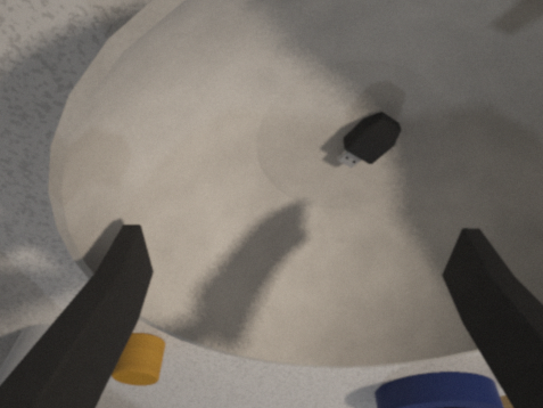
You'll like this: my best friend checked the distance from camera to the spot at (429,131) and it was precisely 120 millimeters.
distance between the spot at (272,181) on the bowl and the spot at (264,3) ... 67 millimeters
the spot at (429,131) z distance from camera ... 120 millimeters
